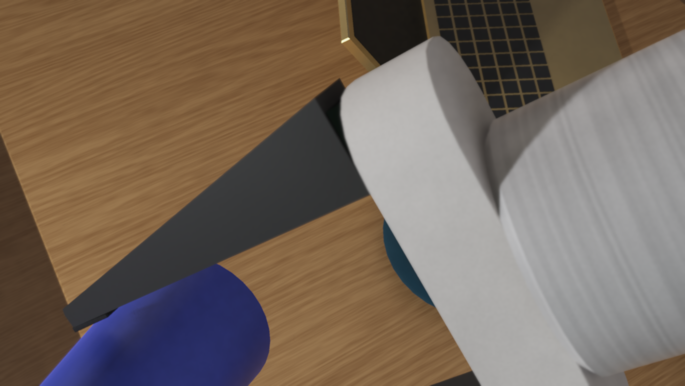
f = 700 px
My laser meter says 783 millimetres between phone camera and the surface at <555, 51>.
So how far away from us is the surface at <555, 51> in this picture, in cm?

78.3 cm.

